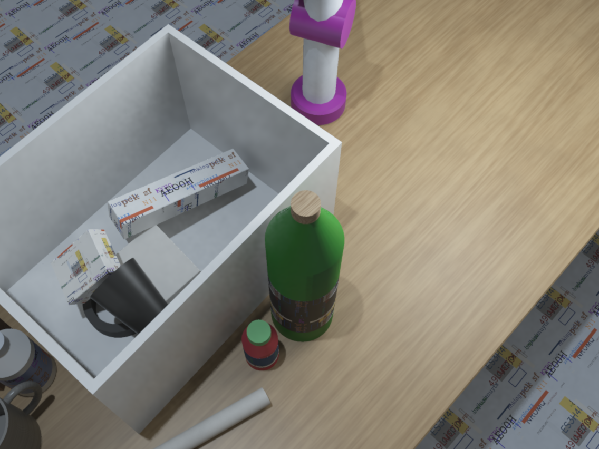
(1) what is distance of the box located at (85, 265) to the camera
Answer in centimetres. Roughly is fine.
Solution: 84 centimeters
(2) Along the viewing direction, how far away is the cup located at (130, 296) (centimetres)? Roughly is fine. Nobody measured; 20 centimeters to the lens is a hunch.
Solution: 79 centimeters
